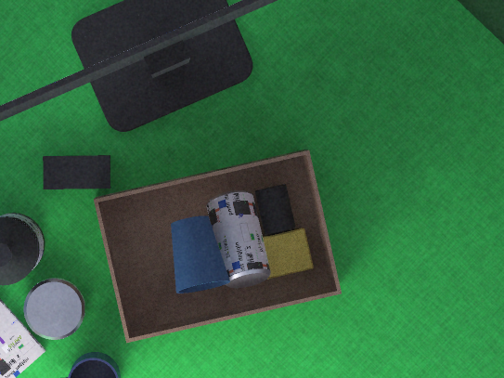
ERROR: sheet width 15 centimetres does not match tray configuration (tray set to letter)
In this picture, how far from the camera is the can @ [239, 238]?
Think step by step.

True size ≈ 13.4 cm
Opposite edges: (227, 191), (249, 286)
Size in pixels = √((249 − 227)² + (286 − 191)²) = 98 px
Focal length ≈ 2720 px
Depth = focal length × true size ÷ size in pixels = 2720 × 13.4 ÷ 98 = 371.9 cm
